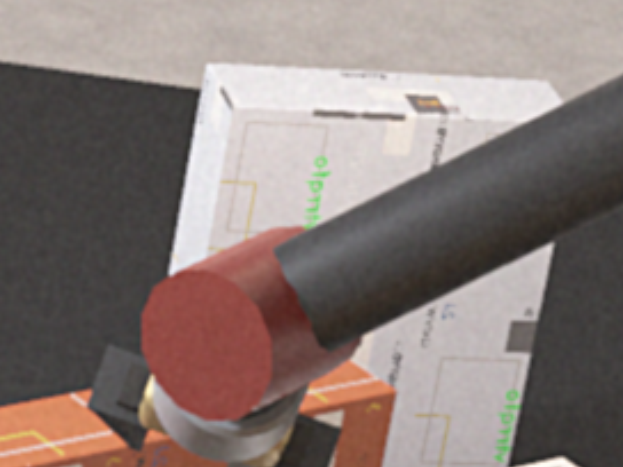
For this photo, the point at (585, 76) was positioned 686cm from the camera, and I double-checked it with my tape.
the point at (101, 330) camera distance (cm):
393
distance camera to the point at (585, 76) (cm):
686
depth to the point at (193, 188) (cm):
359
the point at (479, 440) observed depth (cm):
366
